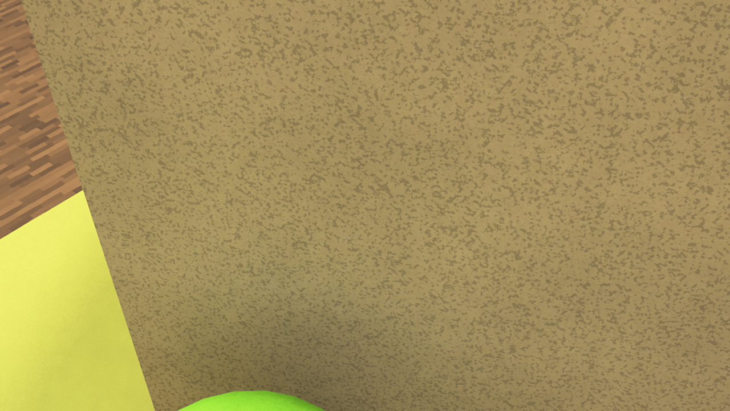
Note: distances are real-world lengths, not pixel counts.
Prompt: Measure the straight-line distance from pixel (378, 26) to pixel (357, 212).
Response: 51 mm

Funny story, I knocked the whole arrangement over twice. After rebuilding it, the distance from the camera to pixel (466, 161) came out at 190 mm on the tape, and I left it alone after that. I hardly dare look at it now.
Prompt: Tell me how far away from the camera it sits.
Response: It's 190 mm away.

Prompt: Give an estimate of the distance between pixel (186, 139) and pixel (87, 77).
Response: It comes to 26 mm.

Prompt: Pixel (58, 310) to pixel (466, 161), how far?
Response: It comes to 209 mm.

